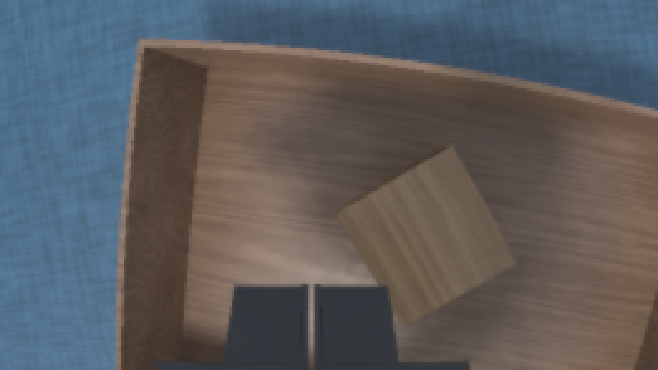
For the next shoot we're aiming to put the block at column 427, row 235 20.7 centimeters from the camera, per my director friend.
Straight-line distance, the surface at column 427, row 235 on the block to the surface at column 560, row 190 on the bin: 6.7 centimeters.
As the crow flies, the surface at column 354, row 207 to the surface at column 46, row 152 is 15.2 centimeters.
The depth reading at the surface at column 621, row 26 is 18 centimeters.
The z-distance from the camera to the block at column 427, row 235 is 15.5 centimeters.
